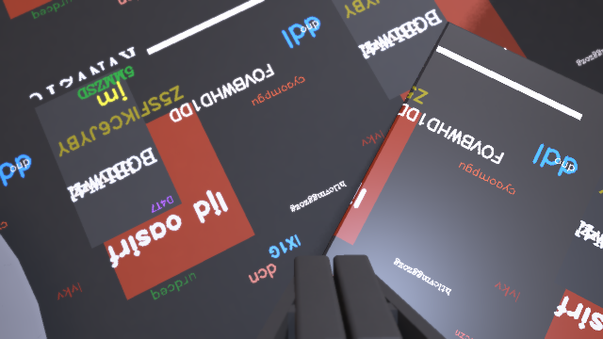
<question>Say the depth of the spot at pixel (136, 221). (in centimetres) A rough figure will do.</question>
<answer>21 cm</answer>
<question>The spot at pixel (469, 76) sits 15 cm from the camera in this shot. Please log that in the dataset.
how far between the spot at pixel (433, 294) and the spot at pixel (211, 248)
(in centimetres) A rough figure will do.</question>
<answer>10 cm</answer>
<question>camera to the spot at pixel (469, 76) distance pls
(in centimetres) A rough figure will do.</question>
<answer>15 cm</answer>
